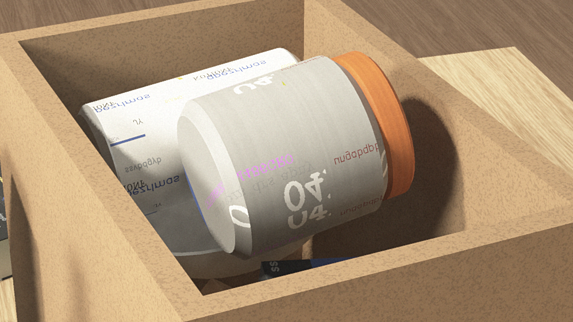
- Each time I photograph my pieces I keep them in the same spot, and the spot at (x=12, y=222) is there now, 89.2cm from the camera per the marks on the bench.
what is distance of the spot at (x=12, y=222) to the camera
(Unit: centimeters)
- 89.2 cm
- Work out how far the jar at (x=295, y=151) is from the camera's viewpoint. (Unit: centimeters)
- 72 cm
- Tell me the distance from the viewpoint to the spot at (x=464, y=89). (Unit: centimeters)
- 133.4 cm
